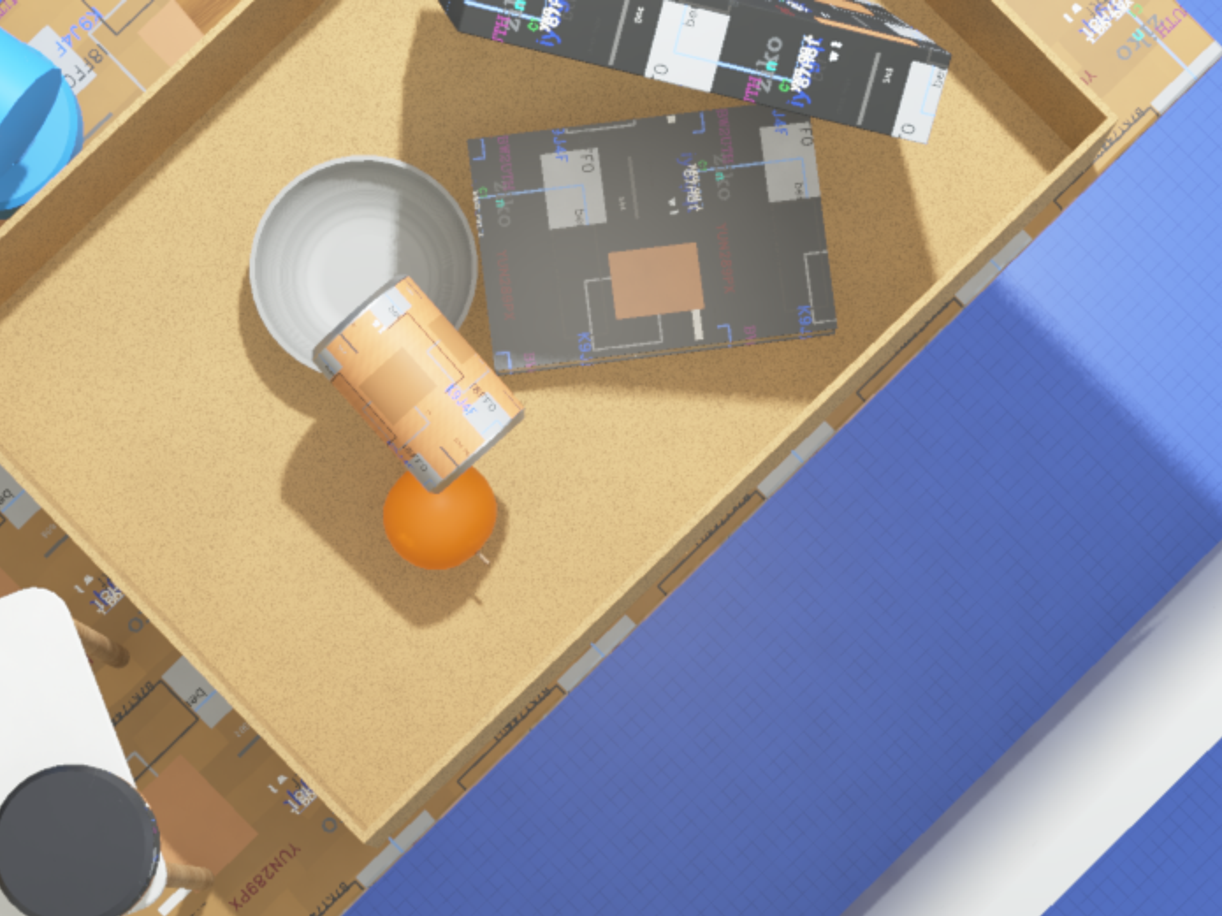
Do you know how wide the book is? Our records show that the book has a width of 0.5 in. 0.5 in can't be right. It looks like about 0.5 feet.
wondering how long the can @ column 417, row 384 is Maybe 0.4 feet.
